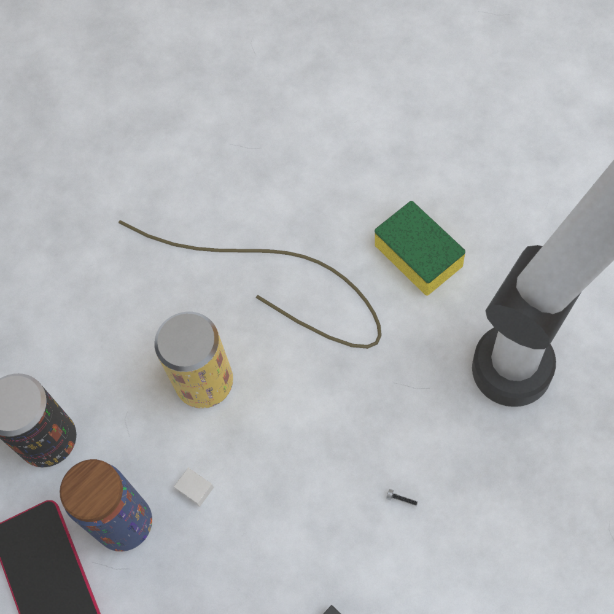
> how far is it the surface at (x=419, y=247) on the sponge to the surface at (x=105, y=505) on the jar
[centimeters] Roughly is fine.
45
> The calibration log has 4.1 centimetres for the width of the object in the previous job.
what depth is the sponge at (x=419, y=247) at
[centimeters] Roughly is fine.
115
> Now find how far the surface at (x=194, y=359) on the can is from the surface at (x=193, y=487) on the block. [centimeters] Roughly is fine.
15
